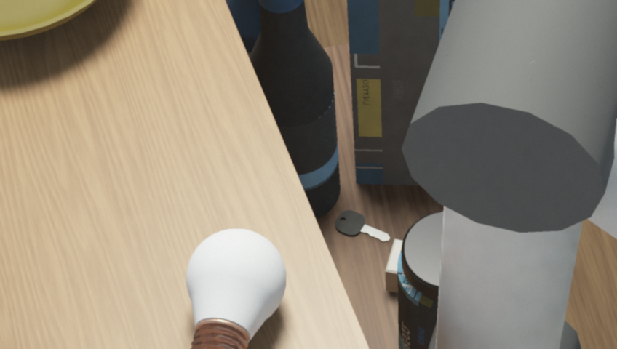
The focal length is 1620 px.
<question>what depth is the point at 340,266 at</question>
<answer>It's about 1165 millimeters away.</answer>
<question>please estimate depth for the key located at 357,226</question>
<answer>About 1181 millimeters.</answer>
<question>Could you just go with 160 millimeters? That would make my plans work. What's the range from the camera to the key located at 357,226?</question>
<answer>The key located at 357,226 sits about 1181 millimeters away.</answer>
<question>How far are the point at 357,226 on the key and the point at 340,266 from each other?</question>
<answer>Somewhere around 35 millimeters.</answer>
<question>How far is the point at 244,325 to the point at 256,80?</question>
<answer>Looks like 173 millimeters.</answer>
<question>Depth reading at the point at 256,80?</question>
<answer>862 millimeters or so.</answer>
